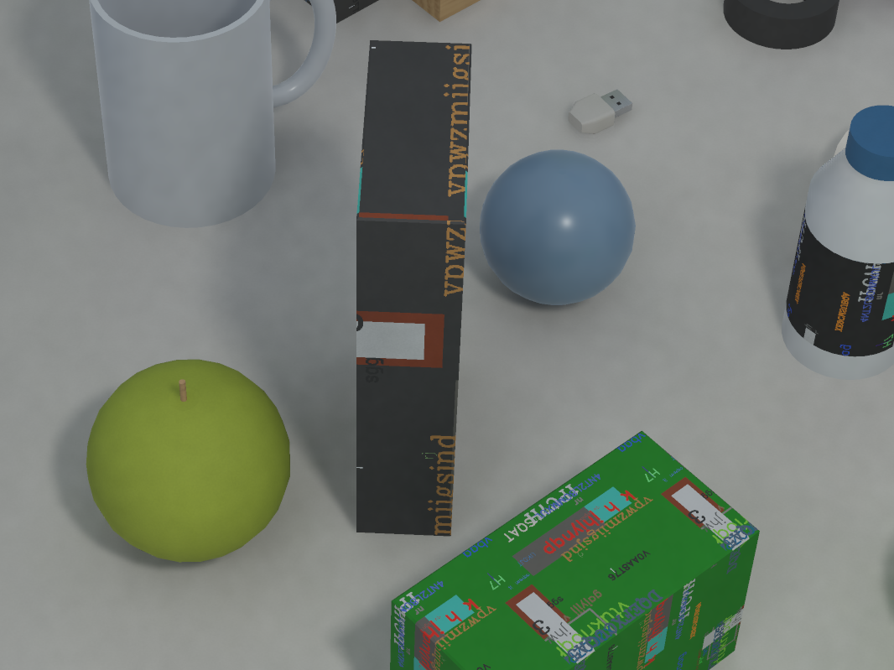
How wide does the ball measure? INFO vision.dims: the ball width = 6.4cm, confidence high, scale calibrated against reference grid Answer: 6.4cm.
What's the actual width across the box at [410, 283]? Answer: 3.7cm.
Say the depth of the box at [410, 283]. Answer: 81.9cm.
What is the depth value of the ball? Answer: 96.2cm.
